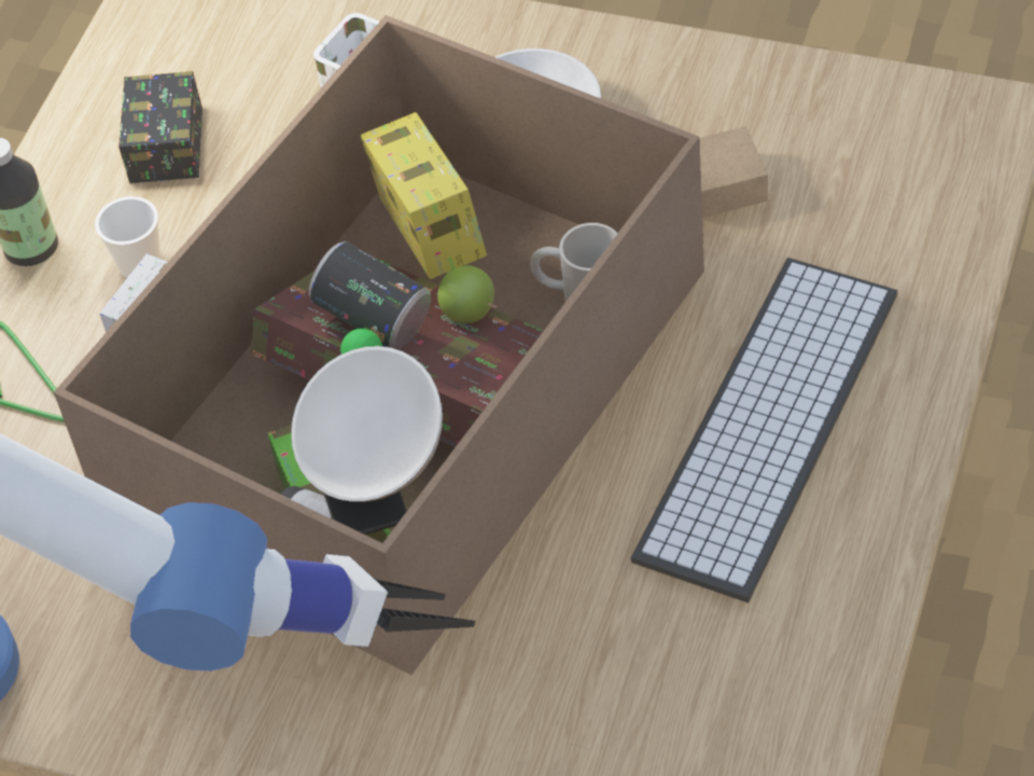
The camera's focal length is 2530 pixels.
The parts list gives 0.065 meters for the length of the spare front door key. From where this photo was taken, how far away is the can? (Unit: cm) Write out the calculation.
Actual size ≈ 12.4 cm
Edges: (318, 265), (420, 325)
Size in pixels = √((420 - 318)² + (325 - 265)²) = 118 px
Distance = focal length × actual size / size in pixels = 2530 × 12.4 / 118 = 265.9 cm
